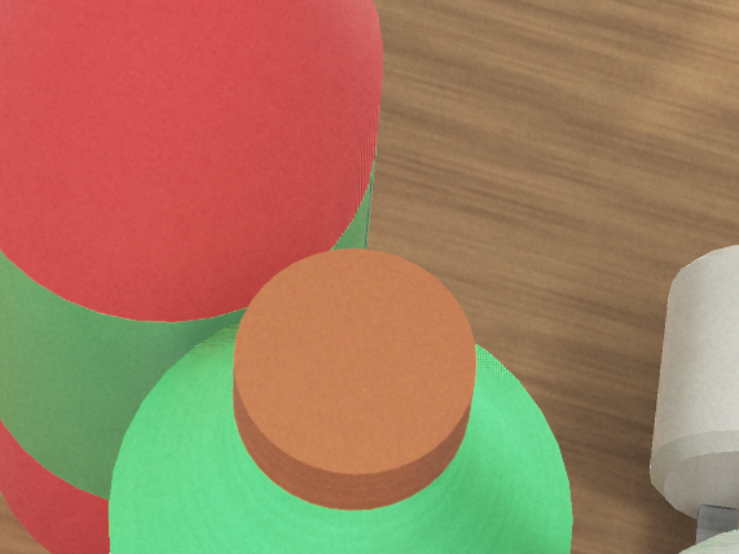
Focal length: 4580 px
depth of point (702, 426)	71.9 cm
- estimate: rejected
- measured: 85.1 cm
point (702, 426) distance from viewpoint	85.1 cm
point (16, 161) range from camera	72.7 cm
